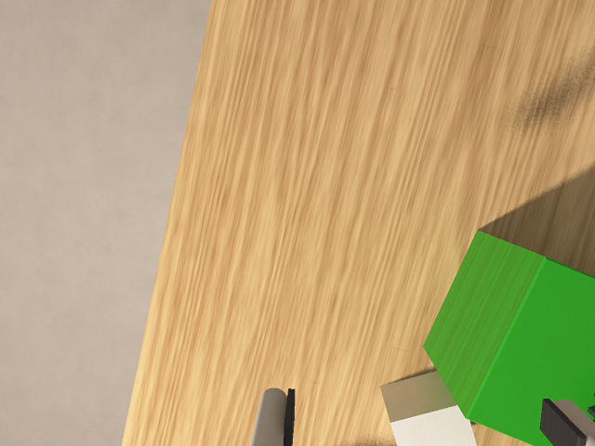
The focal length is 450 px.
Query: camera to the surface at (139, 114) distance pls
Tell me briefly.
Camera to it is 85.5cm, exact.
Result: 85.5cm.
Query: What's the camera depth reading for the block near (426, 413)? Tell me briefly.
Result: Depth: 23.4cm.
